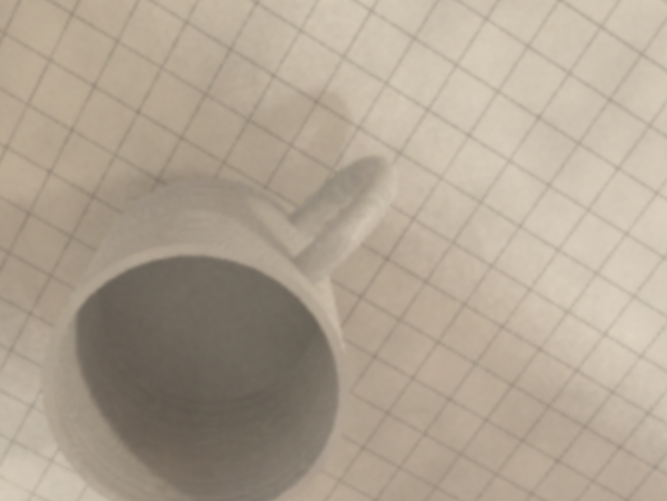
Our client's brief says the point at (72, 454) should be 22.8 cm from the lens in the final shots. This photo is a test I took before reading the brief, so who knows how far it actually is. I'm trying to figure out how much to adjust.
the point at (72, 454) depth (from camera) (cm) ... 27.1
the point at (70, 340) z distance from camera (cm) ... 28.9
